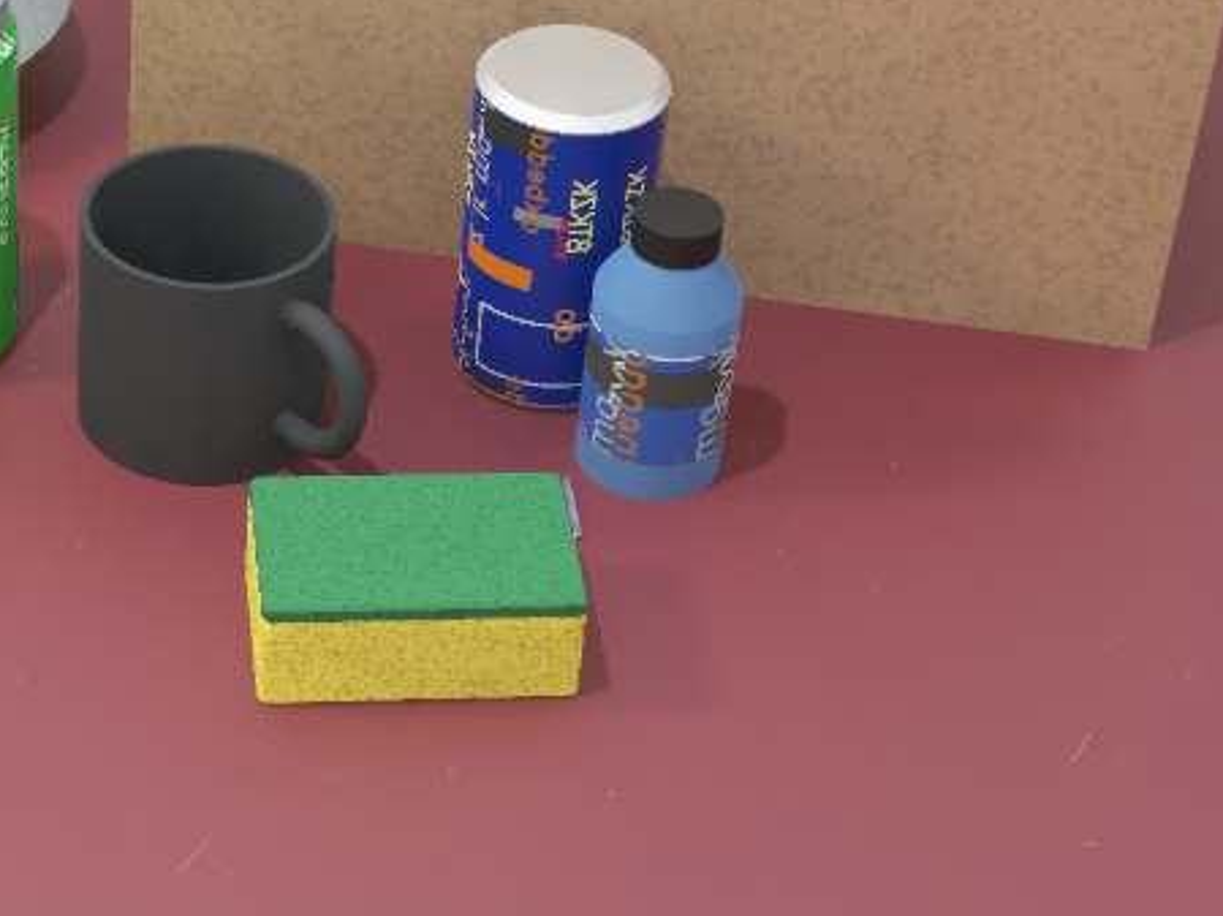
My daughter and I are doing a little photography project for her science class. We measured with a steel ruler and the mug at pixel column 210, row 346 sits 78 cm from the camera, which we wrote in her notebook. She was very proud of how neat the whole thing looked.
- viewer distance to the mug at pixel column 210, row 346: 78 cm
